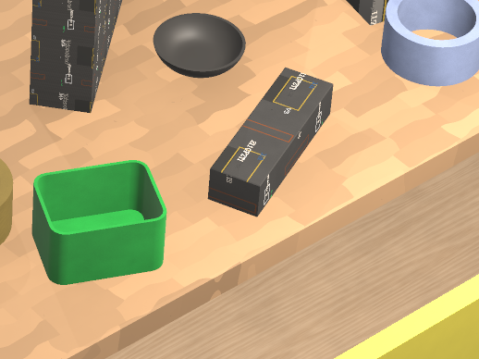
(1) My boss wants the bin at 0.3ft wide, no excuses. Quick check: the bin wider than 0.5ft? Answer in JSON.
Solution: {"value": false}
